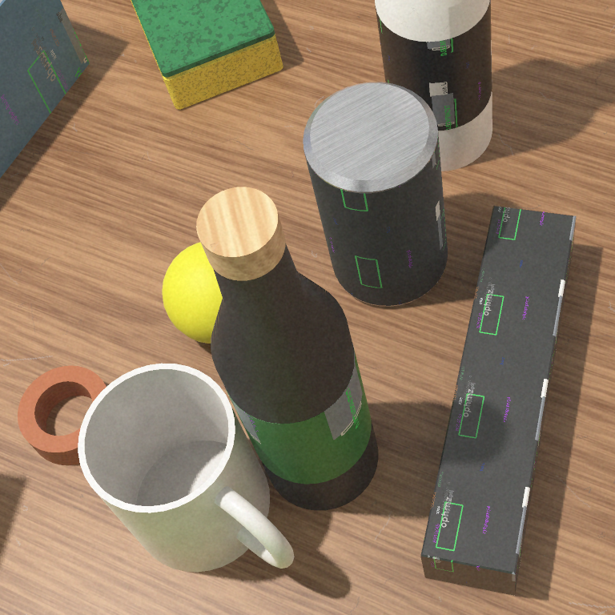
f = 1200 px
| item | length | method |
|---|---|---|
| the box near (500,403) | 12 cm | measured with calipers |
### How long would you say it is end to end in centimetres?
12 centimetres

